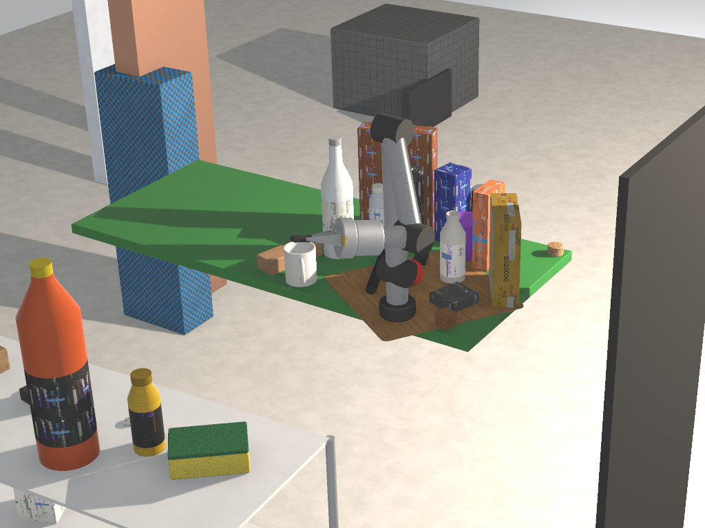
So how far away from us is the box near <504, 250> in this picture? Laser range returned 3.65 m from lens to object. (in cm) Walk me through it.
Distance from the camera ~ 365.0 cm, as given
So the depth is 365.0 cm.
